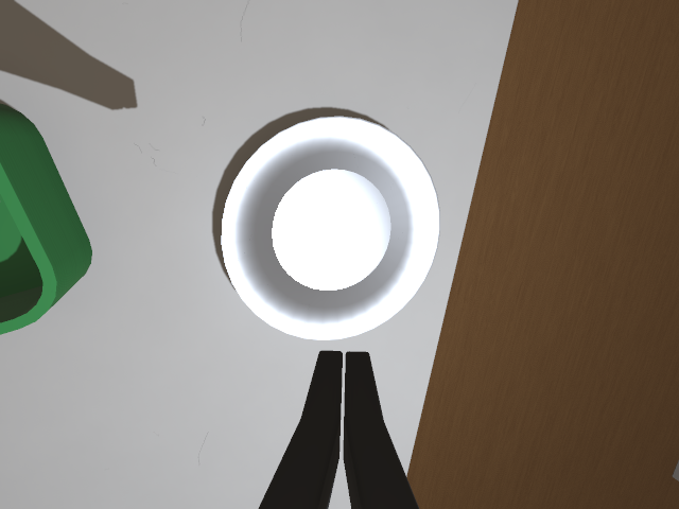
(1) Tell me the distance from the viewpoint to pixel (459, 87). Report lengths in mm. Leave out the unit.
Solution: 355
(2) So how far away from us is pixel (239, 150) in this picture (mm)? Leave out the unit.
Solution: 313
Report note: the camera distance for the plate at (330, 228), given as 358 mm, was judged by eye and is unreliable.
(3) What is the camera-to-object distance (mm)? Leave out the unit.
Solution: 349
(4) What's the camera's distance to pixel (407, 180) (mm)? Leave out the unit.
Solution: 347
